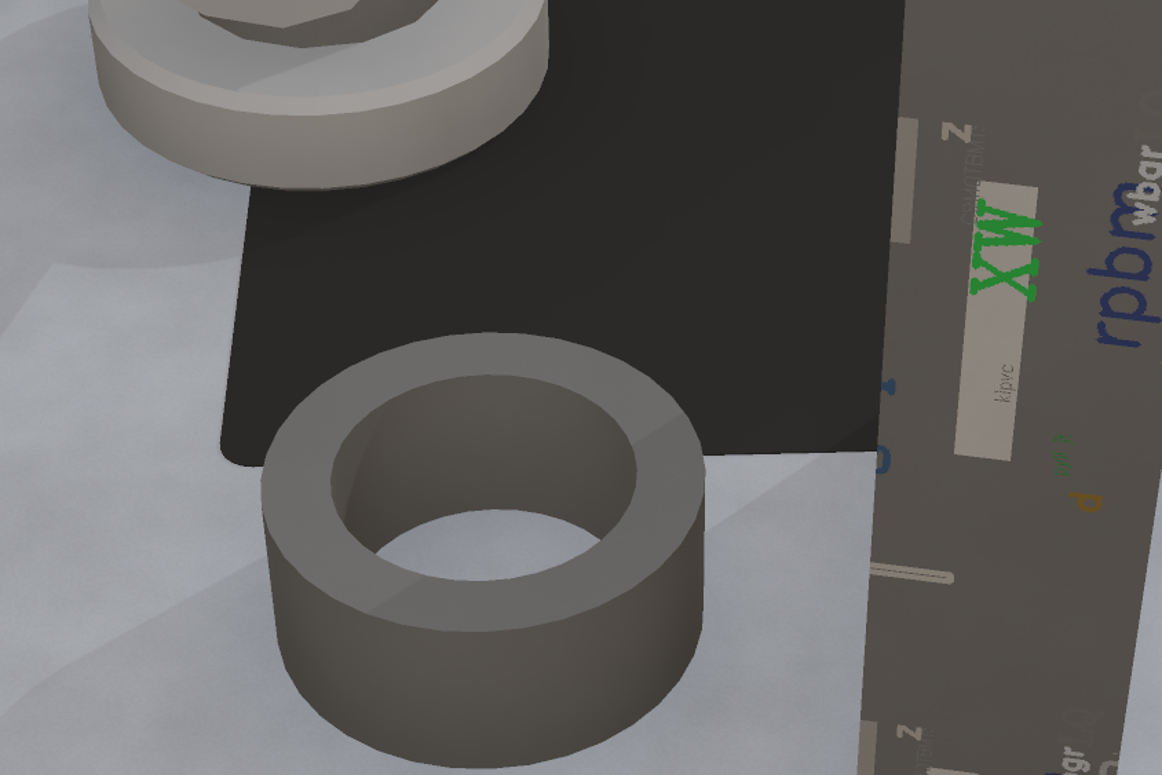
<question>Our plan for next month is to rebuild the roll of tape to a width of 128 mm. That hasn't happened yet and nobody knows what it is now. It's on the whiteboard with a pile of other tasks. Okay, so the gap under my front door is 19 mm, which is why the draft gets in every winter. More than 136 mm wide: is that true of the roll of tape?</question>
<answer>no</answer>
